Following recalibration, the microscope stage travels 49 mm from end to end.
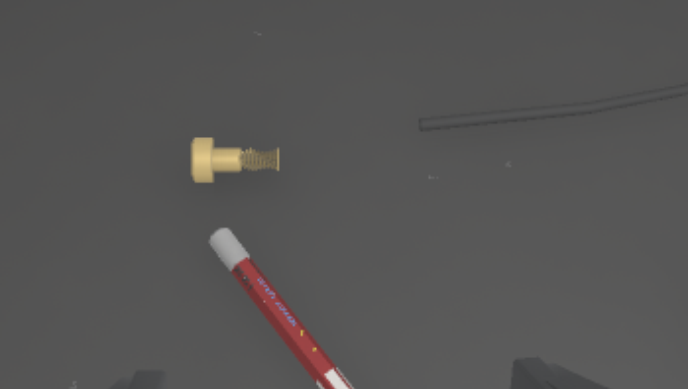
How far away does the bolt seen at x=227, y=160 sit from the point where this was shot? ~227 mm.
